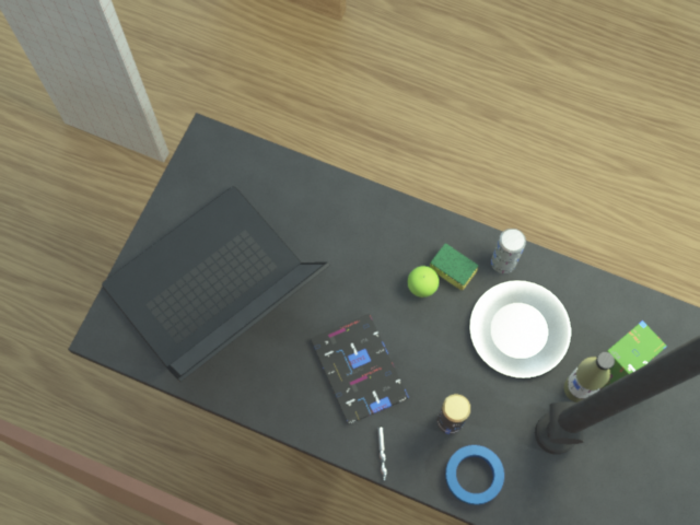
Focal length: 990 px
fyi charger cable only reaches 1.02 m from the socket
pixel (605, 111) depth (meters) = 3.1
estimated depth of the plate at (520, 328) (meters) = 2.07
